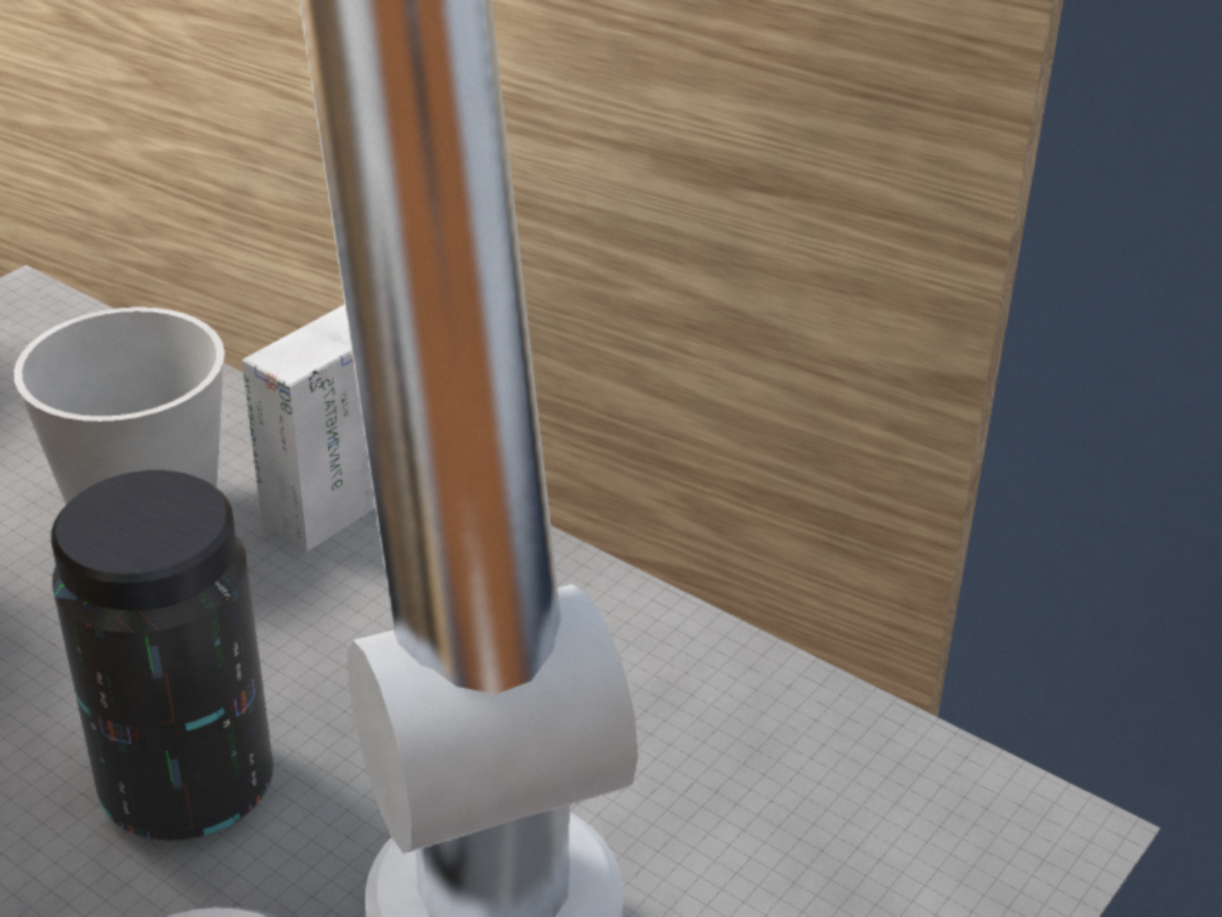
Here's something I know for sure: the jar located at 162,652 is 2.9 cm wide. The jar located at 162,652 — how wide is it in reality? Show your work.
Real size ≈ 2.9 cm (from the question)
There's nothing to calculate: the width is 2.9 cm.
